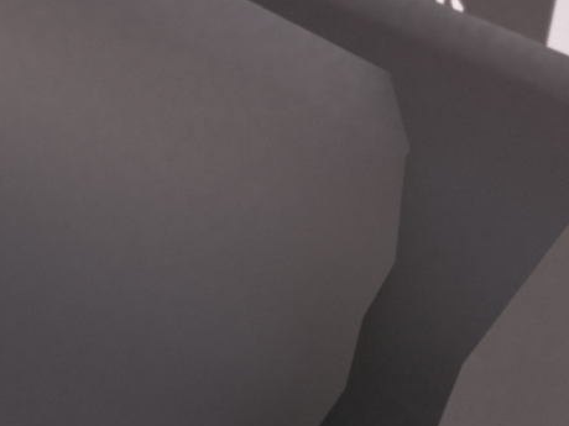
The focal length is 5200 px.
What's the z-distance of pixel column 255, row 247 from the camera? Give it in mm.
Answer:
561
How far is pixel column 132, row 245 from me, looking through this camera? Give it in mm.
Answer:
545
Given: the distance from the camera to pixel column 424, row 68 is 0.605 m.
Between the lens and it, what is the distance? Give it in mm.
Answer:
605
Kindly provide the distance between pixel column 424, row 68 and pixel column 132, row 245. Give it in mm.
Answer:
71
